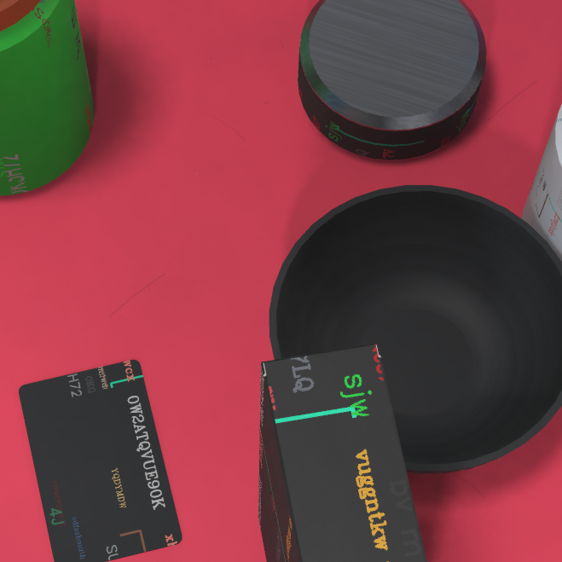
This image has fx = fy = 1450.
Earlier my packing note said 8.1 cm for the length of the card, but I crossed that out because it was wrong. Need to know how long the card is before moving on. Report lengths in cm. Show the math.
Depth ≈ 61.9 cm
Edge pixels: (77, 373), (120, 558)
Size in pixels = √((120 − 77)² + (558 − 373)²) = 190 px
Actual size = depth × size in pixels / focal length = 61.9 × 190 / 1450 = 8.1 cm
